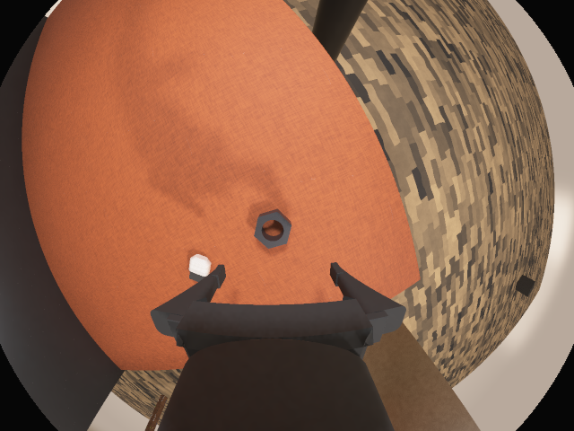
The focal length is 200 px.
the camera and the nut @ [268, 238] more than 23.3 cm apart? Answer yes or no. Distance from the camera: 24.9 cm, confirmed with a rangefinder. Yes
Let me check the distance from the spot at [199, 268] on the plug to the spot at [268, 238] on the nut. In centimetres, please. It comes to 10.9 cm.
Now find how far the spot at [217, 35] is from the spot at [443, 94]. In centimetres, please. I get 148.4 cm.
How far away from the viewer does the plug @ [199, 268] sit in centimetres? Depth: 25.1 cm.
